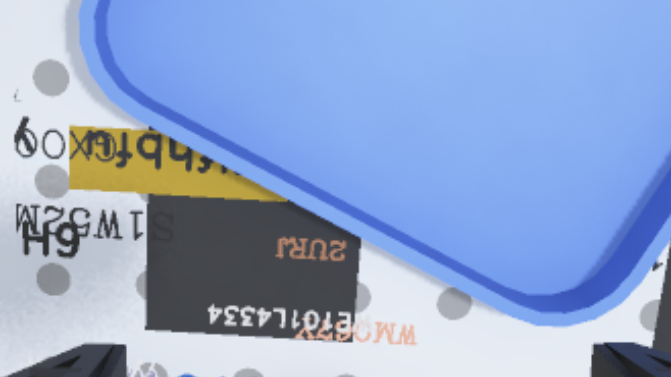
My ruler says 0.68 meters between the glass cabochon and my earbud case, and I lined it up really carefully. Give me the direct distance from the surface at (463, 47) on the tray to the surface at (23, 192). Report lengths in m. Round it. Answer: 0.18
